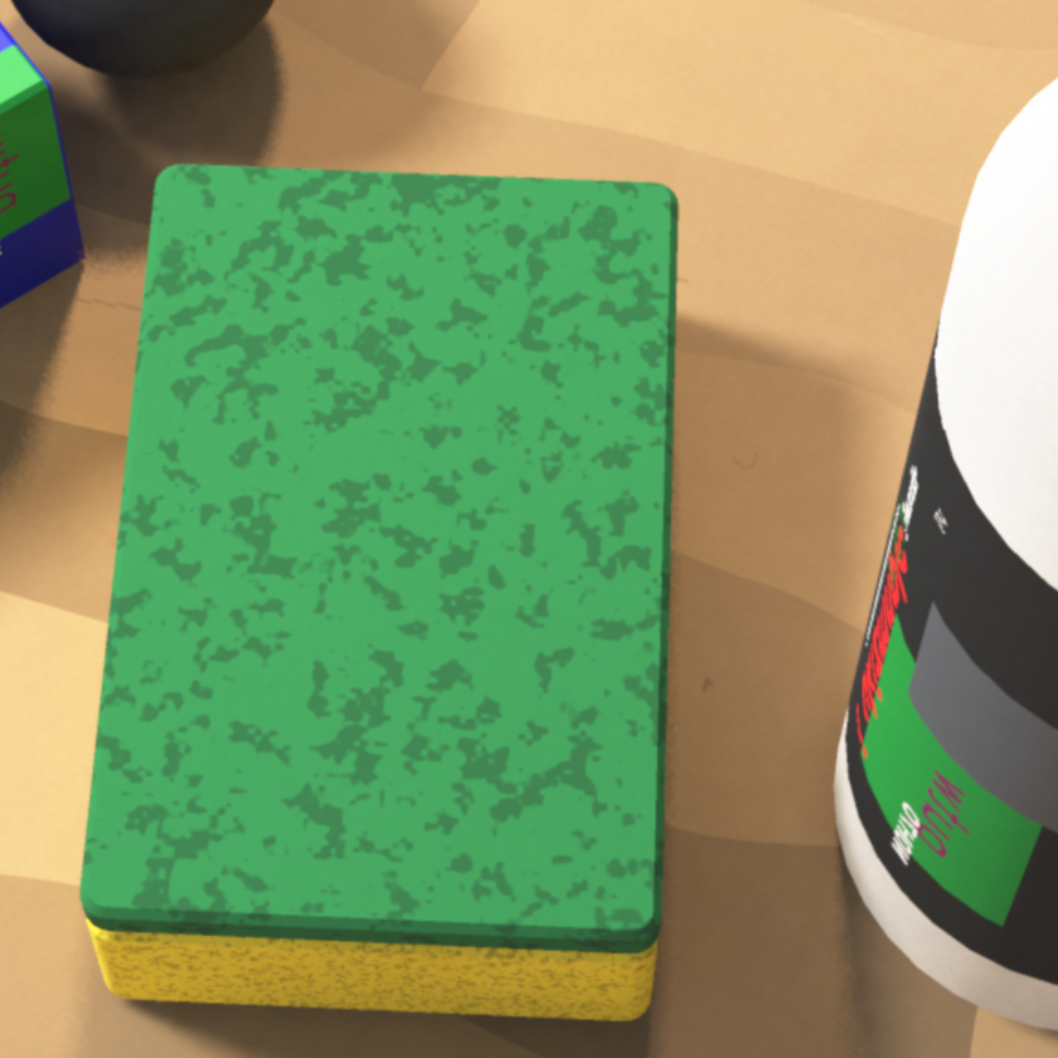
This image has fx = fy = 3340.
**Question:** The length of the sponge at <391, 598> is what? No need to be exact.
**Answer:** 10 cm.

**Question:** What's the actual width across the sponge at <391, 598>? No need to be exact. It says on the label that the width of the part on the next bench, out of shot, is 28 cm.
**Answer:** 6 cm.

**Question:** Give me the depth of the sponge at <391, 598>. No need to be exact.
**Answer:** 38 cm.

